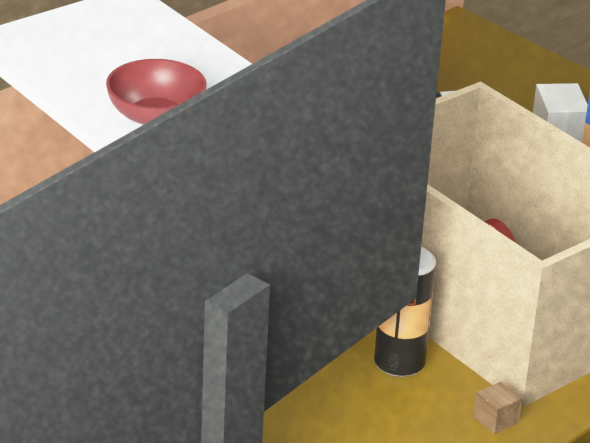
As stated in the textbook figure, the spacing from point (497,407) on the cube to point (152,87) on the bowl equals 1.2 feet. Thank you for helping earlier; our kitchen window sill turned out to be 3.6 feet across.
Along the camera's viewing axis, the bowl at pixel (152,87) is 4.9 feet out.
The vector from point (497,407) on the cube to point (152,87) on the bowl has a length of 1.2 feet.
